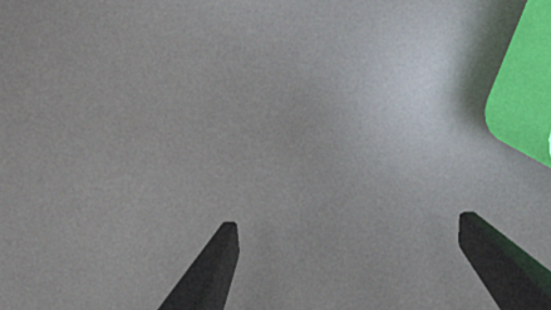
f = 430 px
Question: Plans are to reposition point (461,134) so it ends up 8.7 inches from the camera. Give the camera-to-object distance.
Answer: ~8.2 inches

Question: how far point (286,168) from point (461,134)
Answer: ~3.5 inches

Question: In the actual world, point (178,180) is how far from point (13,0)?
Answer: ~4.3 inches

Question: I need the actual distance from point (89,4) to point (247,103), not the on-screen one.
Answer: ~3.3 inches

